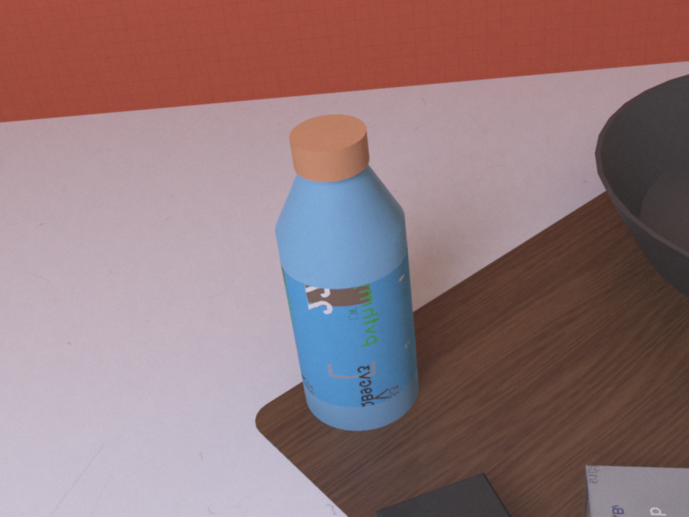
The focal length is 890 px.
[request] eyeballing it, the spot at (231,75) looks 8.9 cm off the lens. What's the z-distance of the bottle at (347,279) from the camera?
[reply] approx. 35 cm
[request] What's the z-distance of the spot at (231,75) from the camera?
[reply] approx. 88.7 cm
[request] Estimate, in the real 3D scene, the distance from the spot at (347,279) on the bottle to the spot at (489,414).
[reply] approx. 10.2 cm
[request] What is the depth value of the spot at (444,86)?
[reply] approx. 67.4 cm
